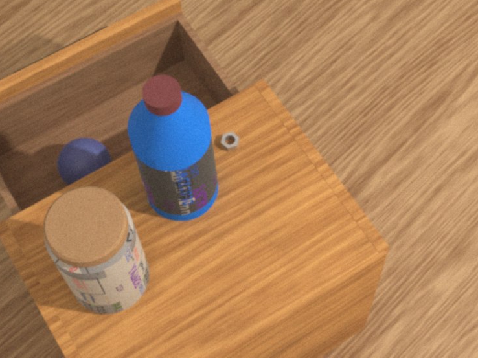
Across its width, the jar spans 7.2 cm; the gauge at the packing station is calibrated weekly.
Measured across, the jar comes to 7.2 cm.
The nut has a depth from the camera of 95.6 cm.
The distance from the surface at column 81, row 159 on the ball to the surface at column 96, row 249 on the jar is 28.5 cm.
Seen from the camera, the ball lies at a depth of 102.5 cm.
